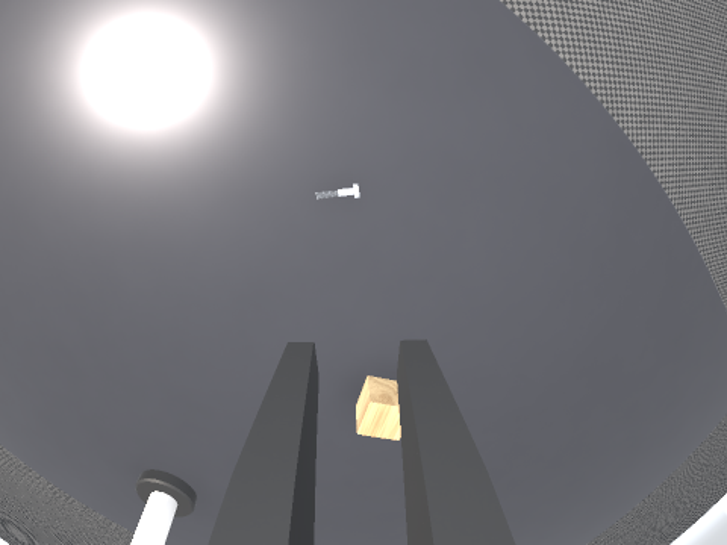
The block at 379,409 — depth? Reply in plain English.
Around 331 mm.

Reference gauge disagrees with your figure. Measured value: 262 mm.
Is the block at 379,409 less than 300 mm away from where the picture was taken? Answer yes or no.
Yes.

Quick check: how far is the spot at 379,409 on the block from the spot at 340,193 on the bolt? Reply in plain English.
Straight line: 153 mm.

